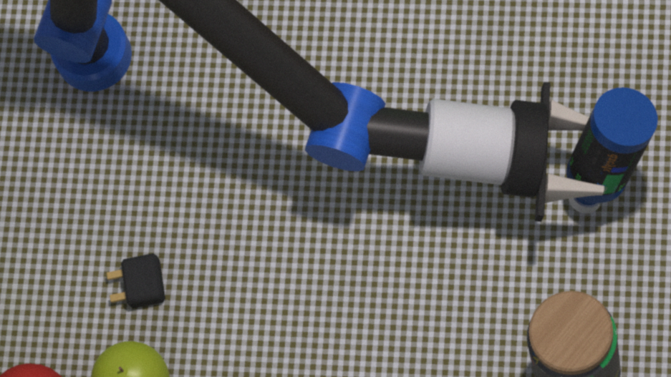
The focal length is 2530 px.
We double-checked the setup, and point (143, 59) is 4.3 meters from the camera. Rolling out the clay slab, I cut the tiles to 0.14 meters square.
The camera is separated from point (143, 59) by 4.3 meters.
